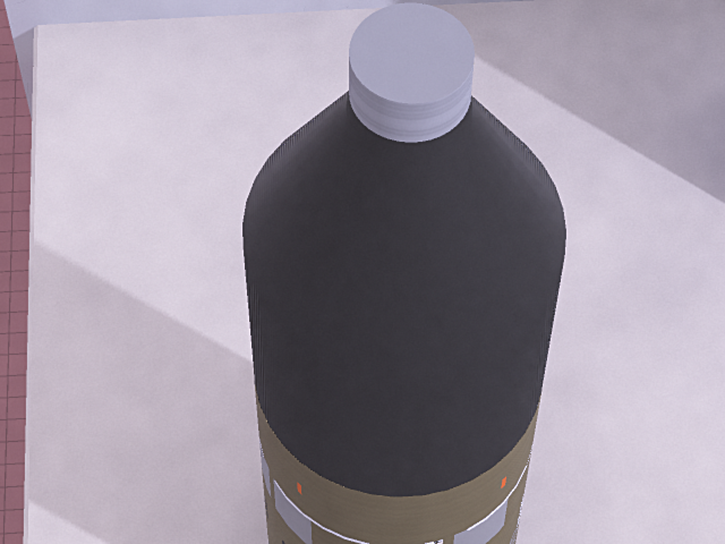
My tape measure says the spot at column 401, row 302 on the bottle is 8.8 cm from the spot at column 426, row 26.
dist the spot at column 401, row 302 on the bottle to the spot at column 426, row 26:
8.8 cm
